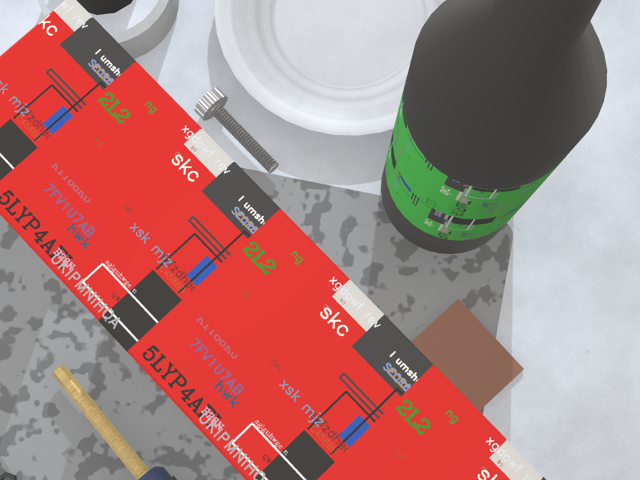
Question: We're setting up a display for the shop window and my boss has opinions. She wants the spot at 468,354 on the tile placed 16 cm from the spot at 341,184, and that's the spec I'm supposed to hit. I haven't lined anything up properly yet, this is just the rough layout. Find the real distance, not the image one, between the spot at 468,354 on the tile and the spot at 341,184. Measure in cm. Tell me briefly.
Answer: 12 cm

